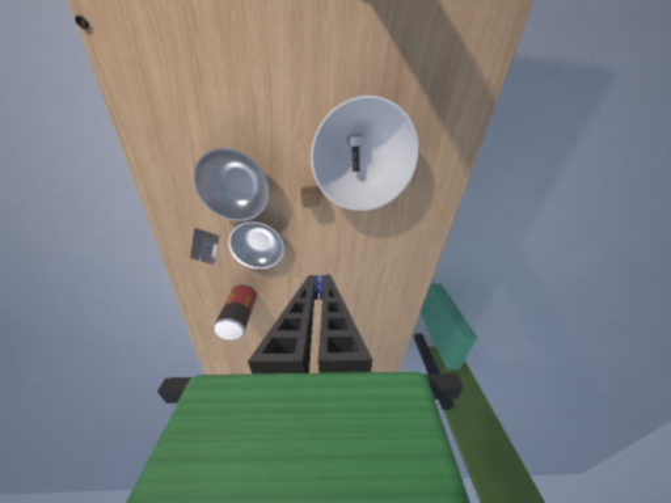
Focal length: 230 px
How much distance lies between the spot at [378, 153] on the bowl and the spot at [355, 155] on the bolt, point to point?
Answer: That's roughly 0.05 m.
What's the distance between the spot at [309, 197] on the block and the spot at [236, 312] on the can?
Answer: Estimated: 0.303 m.
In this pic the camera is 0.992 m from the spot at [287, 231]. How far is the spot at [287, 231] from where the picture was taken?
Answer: That's 0.992 m.
